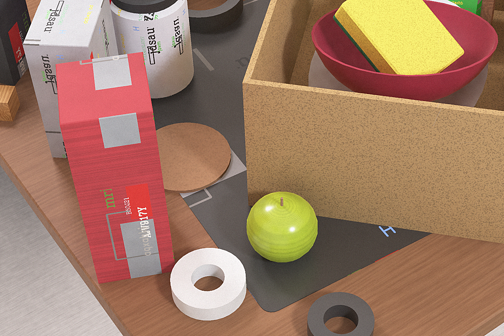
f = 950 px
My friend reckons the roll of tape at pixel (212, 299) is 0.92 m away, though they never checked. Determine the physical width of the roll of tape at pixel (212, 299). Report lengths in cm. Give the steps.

Depth ≈ 90.0 cm
Edge pixels: (171, 289), (245, 278)
Size in the image = sqrt((245 - 171)^2 + (289 - 278)^2) = 75 px
Real size = depth * size in the image / focal length = 90.0 * 75 / 950 = 7.1 cm
